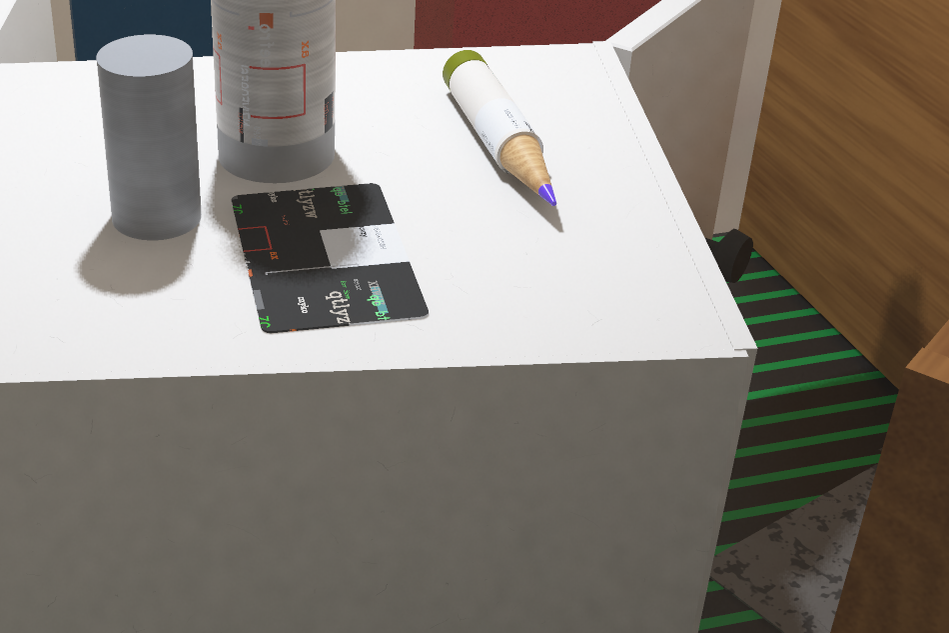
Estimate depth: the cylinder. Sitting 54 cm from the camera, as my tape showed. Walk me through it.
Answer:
Distance from the camera = 54.0 cm (from the question)
Answer: 54.0 cm
